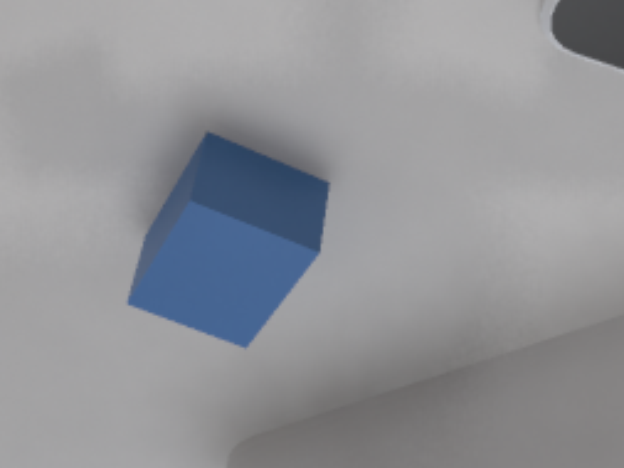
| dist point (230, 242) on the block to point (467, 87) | 6.4 cm |
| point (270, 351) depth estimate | 35.1 cm |
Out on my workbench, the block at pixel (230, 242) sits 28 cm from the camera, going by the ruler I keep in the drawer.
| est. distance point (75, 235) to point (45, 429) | 9.5 cm |
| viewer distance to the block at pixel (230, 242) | 28 cm |
